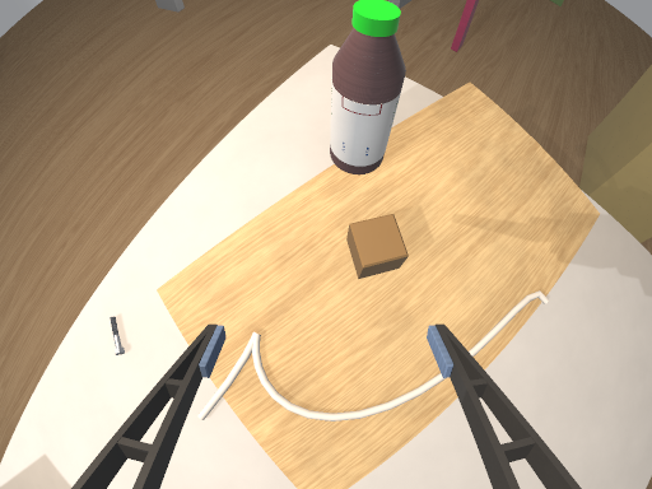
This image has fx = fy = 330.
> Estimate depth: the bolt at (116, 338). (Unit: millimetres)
246 millimeters.
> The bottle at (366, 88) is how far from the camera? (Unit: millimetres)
204 millimeters.
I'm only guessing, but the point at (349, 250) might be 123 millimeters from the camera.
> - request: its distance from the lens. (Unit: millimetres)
283 millimeters.
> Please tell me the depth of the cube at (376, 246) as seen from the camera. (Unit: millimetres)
245 millimeters.
